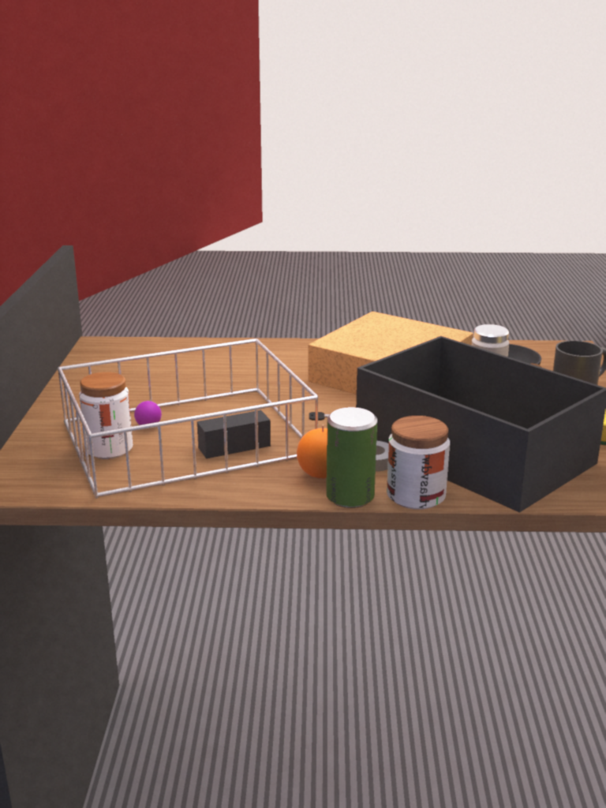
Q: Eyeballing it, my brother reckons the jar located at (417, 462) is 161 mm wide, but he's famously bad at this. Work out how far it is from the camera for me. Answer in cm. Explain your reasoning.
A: True span ≈ 7.8 cm
Endpoints: (388, 460), (447, 464)
Span in pixels = √((447 − 388)² + (464 − 460)²) = 59 px
Focal length ≈ 910 px
Depth = focal length × true span ÷ span in pixels = 910 × 7.8 ÷ 59 = 120.3 cm
